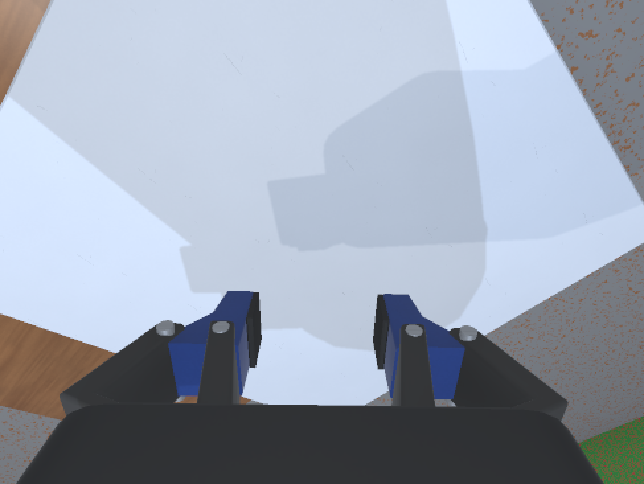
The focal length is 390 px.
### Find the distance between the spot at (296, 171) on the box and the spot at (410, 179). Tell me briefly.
Straight line: 1.7 in.

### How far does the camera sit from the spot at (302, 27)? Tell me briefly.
Roughly 4.5 in from the viewpoint.

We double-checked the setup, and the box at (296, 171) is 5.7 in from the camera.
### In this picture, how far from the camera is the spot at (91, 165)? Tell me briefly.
5.3 in from the camera.

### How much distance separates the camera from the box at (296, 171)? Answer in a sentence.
No need to estimate: it's 5.7 in.

